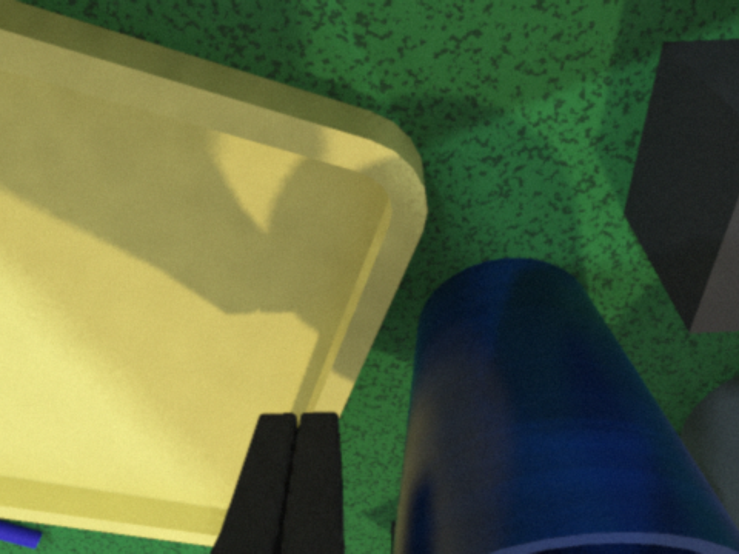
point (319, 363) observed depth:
174 mm
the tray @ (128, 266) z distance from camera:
152 mm
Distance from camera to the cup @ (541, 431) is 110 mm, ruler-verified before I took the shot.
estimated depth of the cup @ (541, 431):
110 mm
